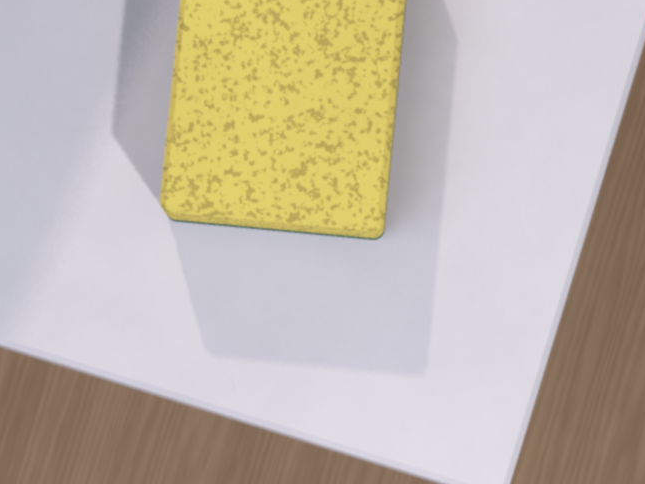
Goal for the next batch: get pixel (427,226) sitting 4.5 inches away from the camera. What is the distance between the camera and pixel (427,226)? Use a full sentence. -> Pixel (427,226) is at a depth of 45.8 inches.
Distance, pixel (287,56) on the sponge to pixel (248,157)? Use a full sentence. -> From pixel (287,56) on the sponge to pixel (248,157) it is 1.4 inches.
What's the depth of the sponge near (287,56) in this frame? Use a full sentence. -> The sponge near (287,56) sits 44.8 inches from the camera.
